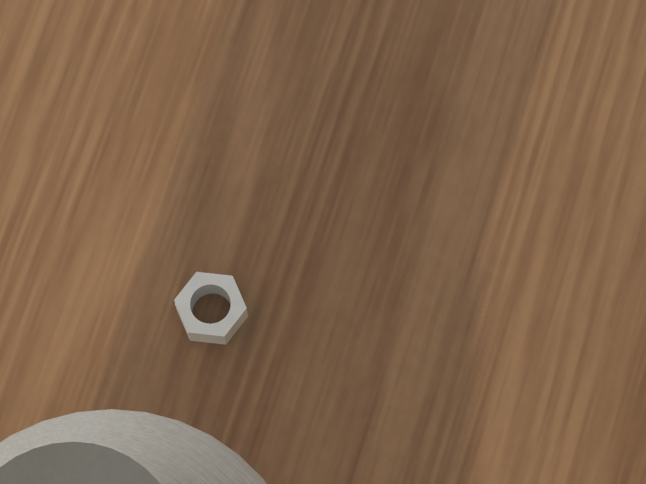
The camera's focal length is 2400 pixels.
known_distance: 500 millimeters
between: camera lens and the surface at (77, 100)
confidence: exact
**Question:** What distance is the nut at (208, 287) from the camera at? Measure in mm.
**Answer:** 483 millimeters

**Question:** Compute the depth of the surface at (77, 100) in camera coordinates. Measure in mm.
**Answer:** 500 millimeters

